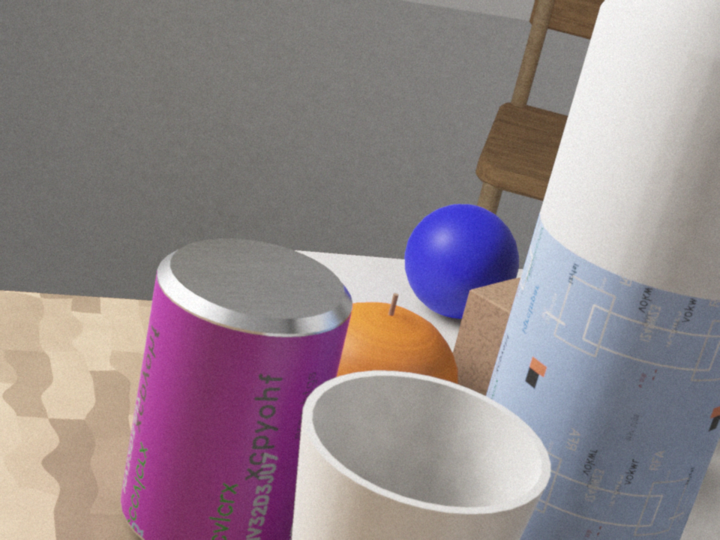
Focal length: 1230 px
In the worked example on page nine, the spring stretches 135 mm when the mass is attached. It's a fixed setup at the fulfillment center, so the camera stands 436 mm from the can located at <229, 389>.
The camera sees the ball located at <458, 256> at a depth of 685 mm.
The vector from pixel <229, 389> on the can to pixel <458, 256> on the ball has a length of 273 mm.
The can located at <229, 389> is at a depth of 436 mm.
